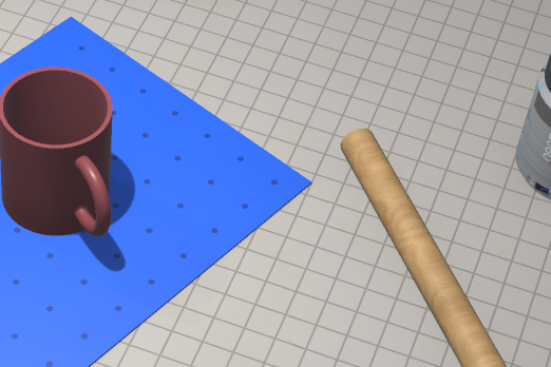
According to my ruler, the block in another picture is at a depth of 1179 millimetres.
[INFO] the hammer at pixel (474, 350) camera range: 1064 millimetres
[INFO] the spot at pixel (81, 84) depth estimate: 1111 millimetres
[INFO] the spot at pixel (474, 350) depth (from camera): 1064 millimetres
